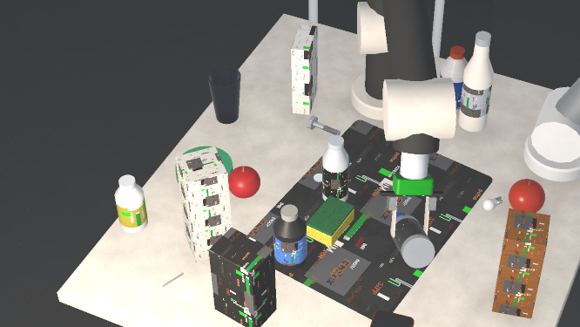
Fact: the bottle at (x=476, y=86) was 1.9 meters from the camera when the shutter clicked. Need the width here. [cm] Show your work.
Distance from the camera = 190.0 cm (as stated)
Edge pixels: (464, 79), (491, 83)
Apparent span = sqrt((491 - 464)^2 + (83 - 79)^2) = 27 px
Focal length ≈ 1090 px
Real span = distance from the camera * apparent span / focal length = 190.0 * 27 / 1090 = 4.7 cm
